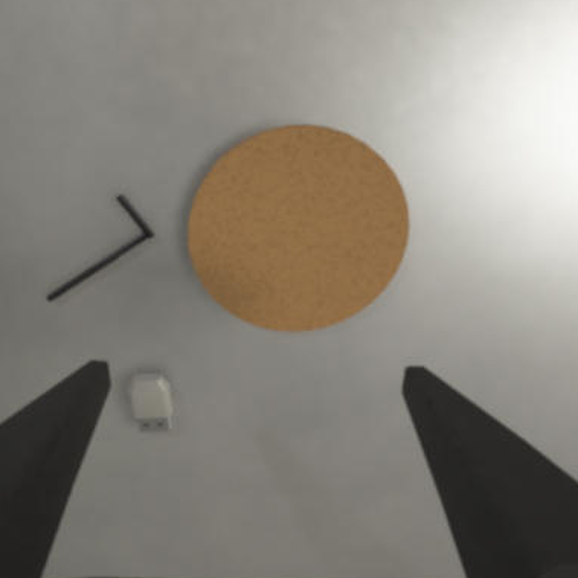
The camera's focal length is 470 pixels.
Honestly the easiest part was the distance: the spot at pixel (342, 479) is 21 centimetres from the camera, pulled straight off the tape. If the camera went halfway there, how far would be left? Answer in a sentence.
It works out to 10.5 centimetres.
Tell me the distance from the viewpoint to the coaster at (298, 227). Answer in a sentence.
The camera is 14.9 centimetres from the coaster at (298, 227).
